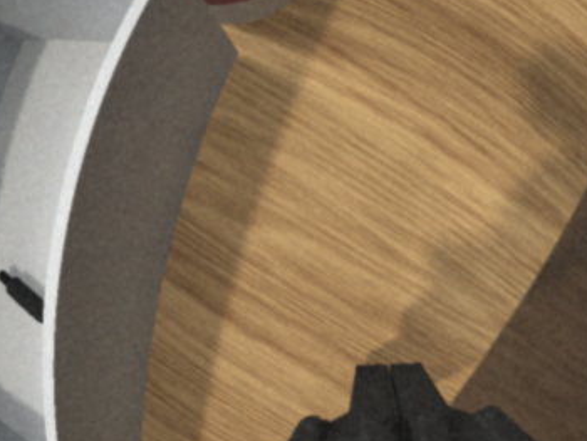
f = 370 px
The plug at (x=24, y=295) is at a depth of 13.4 centimeters.
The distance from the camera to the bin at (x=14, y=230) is 14.5 centimeters.
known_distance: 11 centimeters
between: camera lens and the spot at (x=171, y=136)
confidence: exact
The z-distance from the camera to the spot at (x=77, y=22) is 11.6 centimeters.
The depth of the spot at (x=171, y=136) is 11 centimeters.
